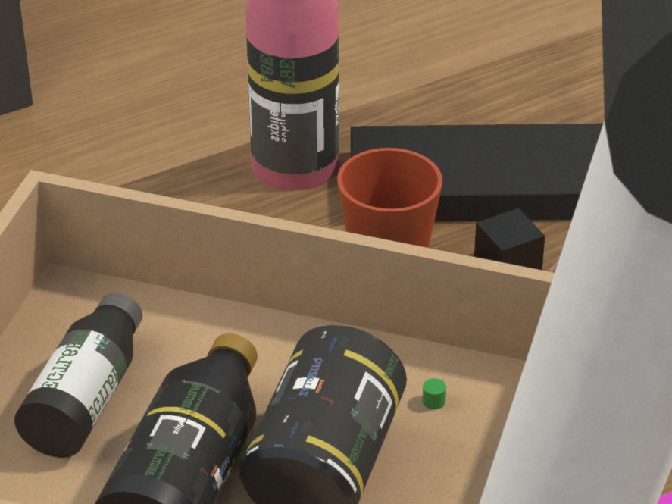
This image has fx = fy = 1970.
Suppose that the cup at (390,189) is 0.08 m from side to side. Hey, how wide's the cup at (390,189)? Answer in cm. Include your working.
Actual size = 8.0 cm (given)
So the width is 8.0 cm.
